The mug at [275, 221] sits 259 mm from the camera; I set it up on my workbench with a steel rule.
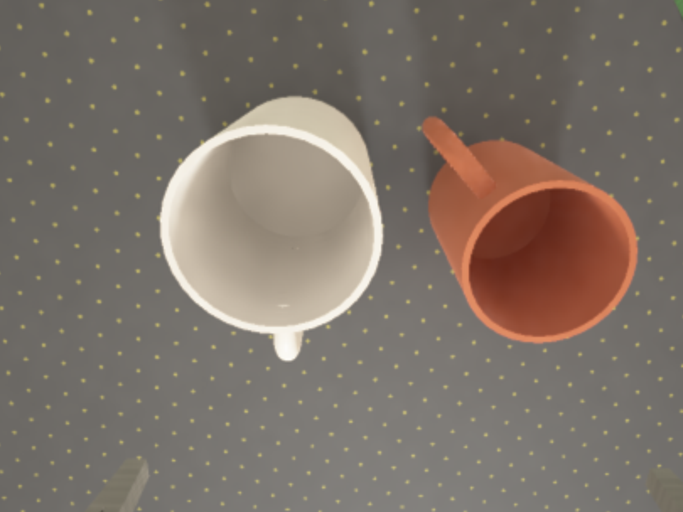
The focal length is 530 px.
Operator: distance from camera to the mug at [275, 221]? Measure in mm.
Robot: 259 mm.
